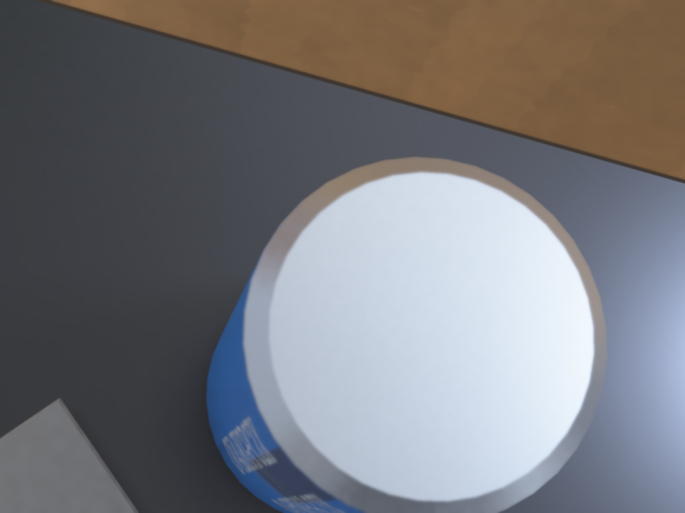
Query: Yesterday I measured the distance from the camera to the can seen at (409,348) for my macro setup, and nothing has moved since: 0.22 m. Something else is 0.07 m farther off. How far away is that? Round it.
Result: 0.29 m
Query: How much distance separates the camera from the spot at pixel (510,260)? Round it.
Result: 0.23 m
